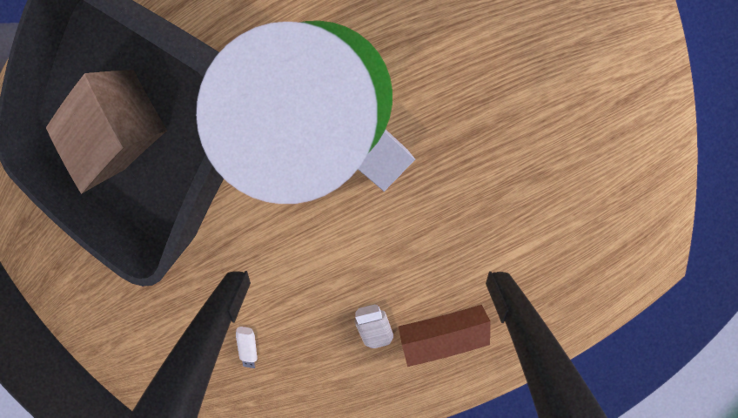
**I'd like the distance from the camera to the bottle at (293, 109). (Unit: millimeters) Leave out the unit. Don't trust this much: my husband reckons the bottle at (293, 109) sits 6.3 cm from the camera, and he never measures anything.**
47

